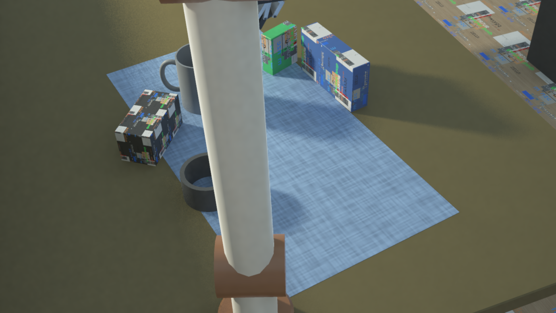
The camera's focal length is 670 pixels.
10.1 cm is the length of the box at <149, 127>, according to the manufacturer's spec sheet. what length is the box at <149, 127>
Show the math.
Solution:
Actual size = 10.1 cm (your figure)
So the length is 10.1 cm.
